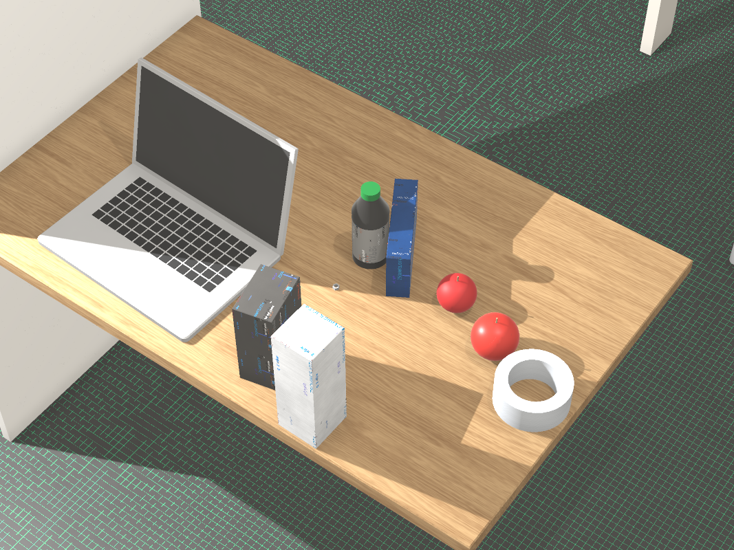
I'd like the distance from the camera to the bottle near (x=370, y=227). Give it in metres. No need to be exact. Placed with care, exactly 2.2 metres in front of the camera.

2.2

